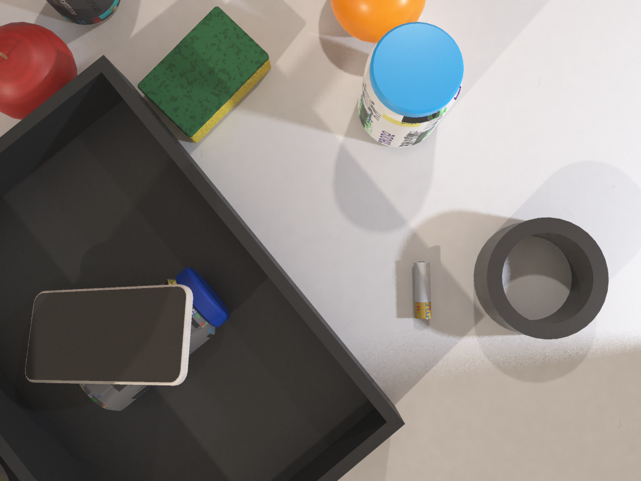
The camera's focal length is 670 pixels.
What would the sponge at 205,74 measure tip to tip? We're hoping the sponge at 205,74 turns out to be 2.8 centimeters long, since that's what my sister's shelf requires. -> Approximately 10 centimeters
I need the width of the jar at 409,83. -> Approximately 7.3 centimeters
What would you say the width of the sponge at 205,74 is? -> Approximately 7.1 centimeters
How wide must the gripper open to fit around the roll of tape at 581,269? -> Approximately 10.9 centimeters
